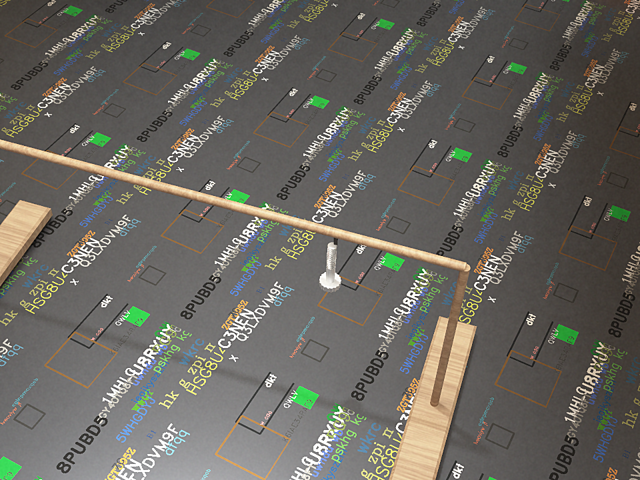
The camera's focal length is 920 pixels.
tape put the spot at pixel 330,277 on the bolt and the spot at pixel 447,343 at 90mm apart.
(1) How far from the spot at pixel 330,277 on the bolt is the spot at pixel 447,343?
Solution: 90mm
